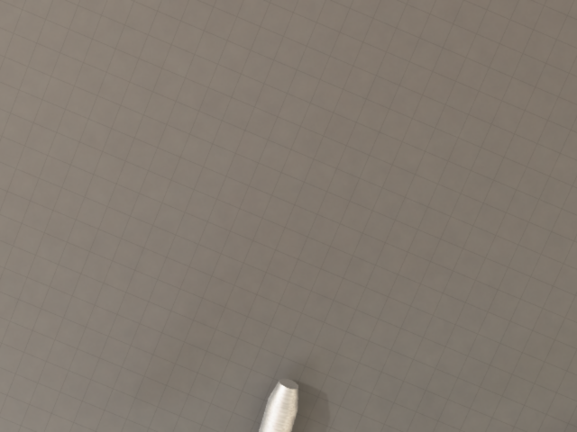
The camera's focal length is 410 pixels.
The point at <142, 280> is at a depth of 137 mm.
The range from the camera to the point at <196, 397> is 140 mm.
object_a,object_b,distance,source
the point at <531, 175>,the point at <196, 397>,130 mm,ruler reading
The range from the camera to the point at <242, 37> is 129 mm.
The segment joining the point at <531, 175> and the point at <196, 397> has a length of 130 mm.
